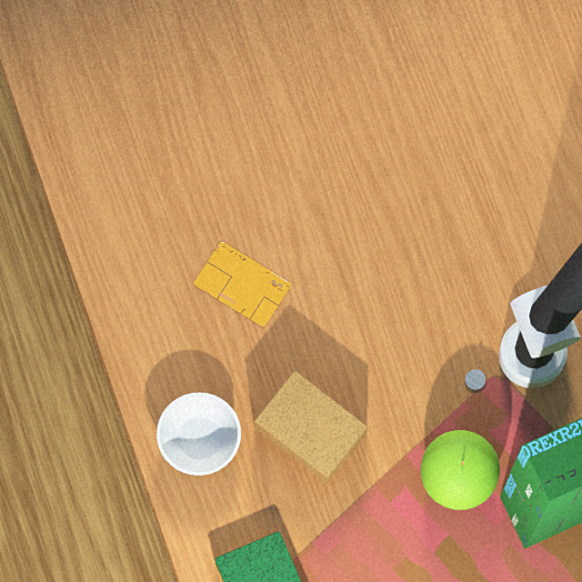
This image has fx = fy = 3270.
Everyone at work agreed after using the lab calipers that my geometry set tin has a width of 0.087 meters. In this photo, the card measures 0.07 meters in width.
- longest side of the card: 0.11 meters.
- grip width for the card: 0.07 meters.
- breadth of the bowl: 0.11 meters.
